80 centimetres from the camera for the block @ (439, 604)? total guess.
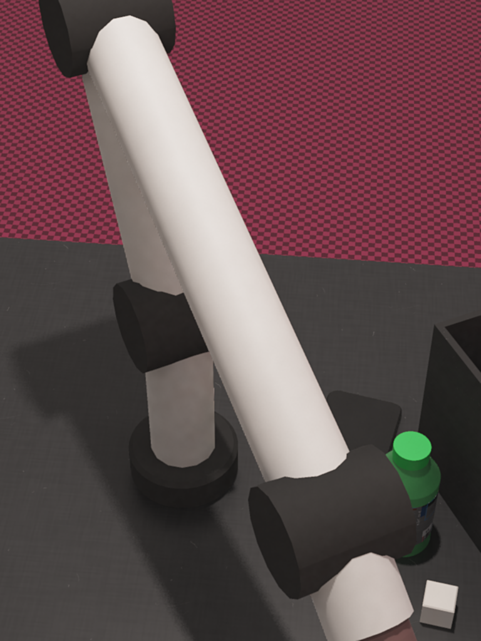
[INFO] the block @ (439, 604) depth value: 98.7 centimetres
